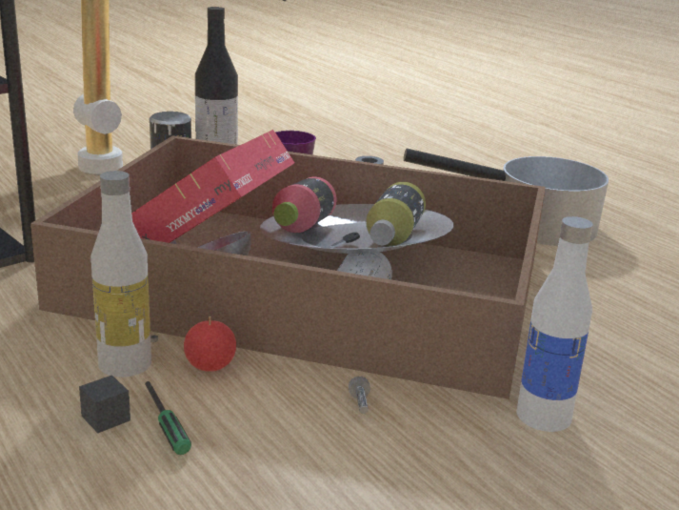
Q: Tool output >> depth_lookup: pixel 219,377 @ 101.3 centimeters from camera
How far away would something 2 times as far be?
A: 202.6 centimeters
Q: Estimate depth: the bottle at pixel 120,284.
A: Roughly 95.5 centimeters
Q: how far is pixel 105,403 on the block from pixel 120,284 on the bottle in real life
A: Roughly 13.1 centimeters
